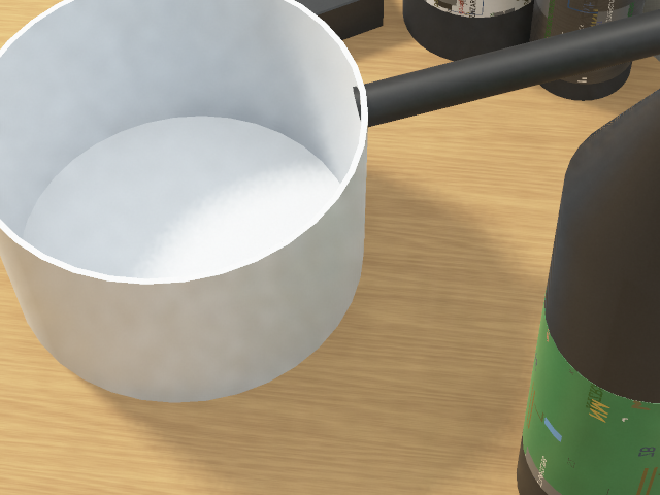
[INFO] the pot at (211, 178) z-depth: 0.869 m.
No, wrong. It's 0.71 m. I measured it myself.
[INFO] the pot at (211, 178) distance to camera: 0.71 m.
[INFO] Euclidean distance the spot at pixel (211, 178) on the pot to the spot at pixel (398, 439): 0.16 m.
